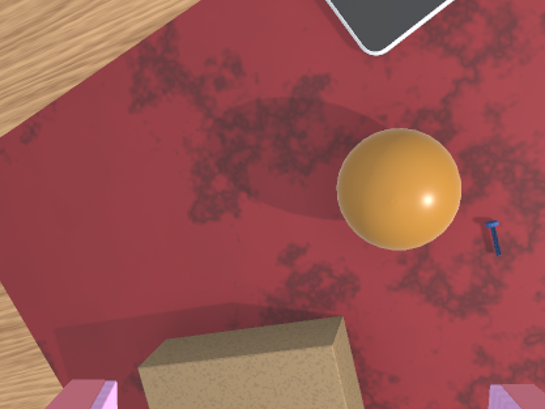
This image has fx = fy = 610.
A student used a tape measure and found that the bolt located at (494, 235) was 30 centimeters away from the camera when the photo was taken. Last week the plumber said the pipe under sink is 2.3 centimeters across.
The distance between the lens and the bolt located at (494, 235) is 30 centimeters.
